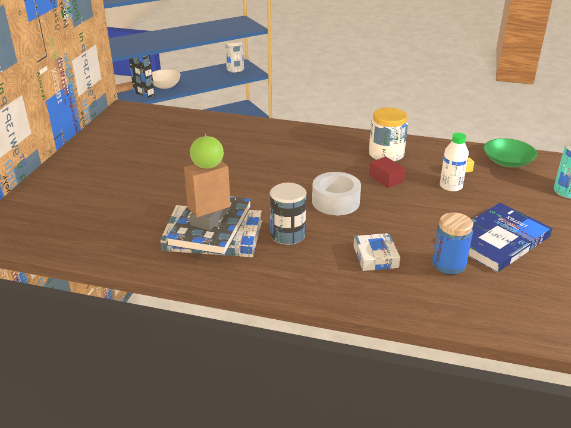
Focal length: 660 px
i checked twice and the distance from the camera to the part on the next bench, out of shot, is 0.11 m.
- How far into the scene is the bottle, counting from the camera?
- approx. 1.5 m
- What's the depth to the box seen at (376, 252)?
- approx. 1.3 m
